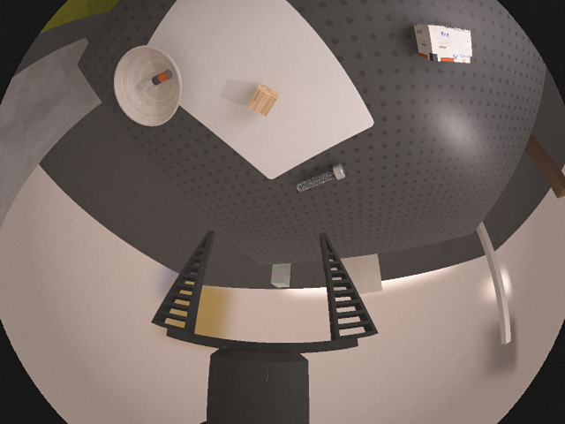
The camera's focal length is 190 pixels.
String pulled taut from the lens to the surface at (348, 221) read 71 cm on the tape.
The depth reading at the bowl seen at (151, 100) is 33.3 cm.
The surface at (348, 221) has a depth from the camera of 71 cm.
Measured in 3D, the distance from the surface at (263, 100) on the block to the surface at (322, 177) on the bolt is 26.6 cm.
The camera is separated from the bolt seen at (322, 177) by 50.4 cm.
